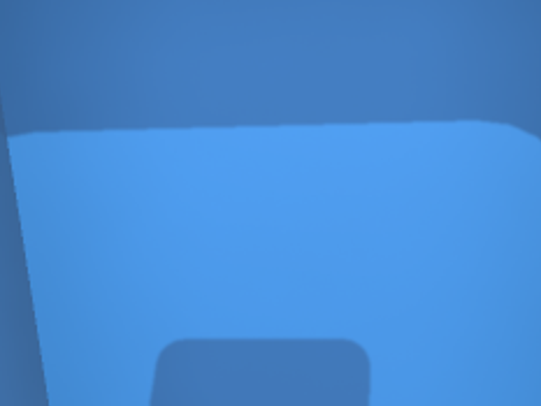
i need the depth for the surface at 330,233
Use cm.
17.8 cm
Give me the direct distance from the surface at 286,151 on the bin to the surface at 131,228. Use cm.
3.8 cm
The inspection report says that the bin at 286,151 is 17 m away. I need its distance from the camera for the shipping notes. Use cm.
17 m can't be right. It looks like about 17.2 cm.
